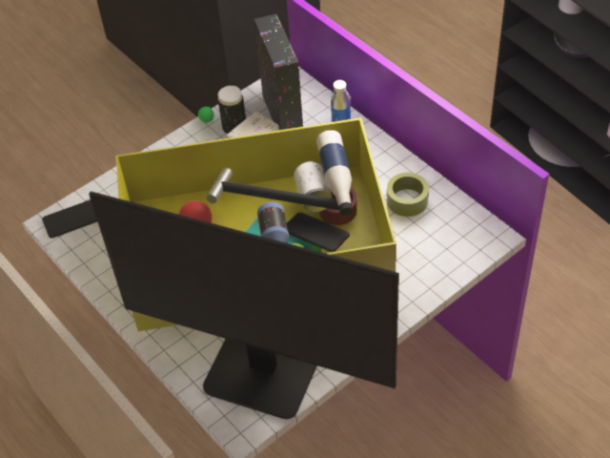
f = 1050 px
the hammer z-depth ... 2.49 metres.
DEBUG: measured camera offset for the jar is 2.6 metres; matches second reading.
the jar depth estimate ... 2.6 metres.
